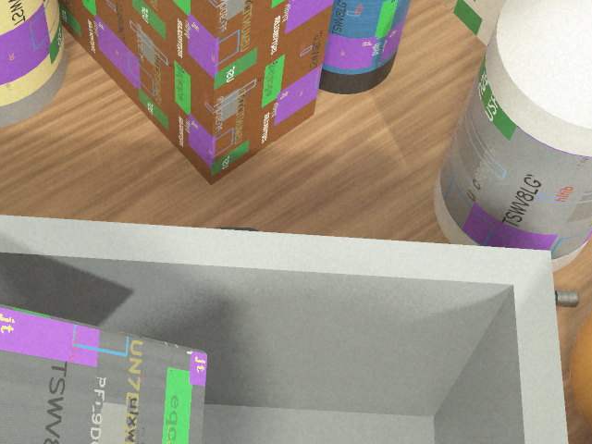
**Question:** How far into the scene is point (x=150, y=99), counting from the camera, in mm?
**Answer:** approximately 456 mm

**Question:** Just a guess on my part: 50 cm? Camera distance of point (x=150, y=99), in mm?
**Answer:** approximately 456 mm

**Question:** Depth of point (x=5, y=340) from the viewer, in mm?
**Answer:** approximately 210 mm

